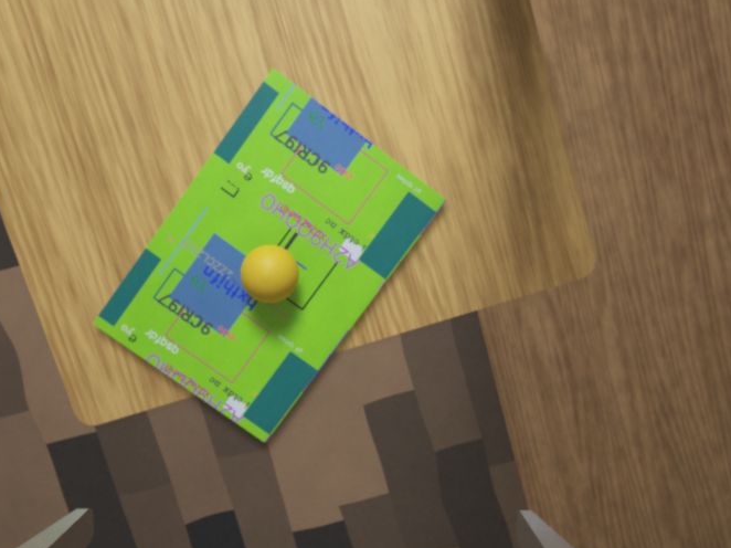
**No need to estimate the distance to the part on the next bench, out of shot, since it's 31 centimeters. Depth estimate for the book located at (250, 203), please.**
40 centimeters.

